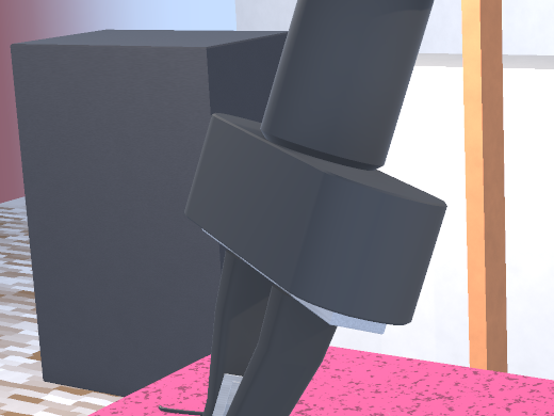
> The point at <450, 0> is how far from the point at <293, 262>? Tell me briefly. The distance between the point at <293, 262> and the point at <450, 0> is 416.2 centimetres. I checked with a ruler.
No need to estimate: it's 416.2 centimetres.
